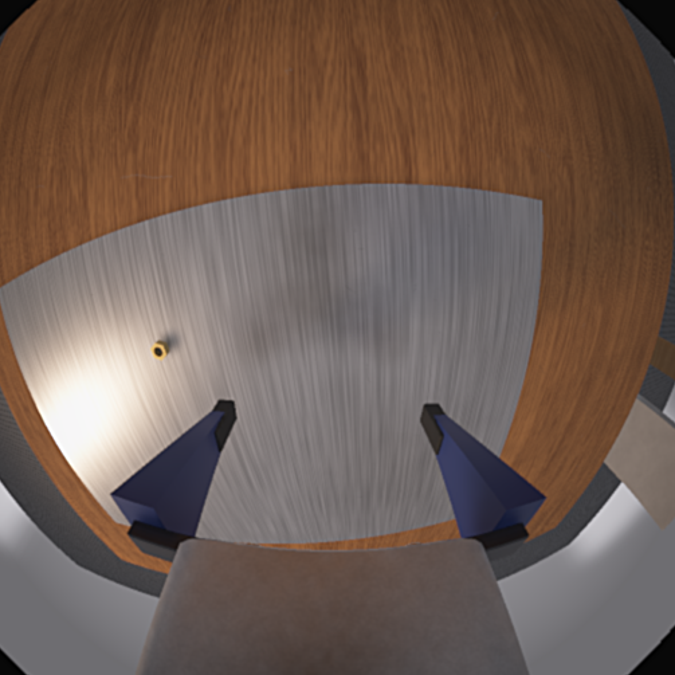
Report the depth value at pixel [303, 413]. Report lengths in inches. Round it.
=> ~6 inches.
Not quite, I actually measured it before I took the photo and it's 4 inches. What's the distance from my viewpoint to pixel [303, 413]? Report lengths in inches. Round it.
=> 4 inches.
